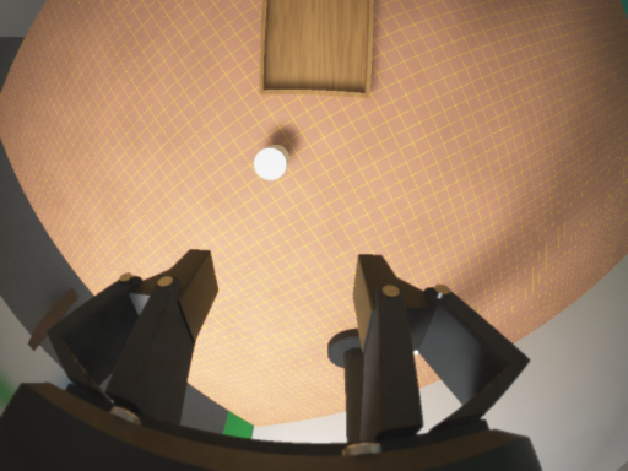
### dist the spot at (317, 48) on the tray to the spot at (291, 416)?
72.8 cm

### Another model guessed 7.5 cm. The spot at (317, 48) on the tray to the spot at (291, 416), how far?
72.8 cm

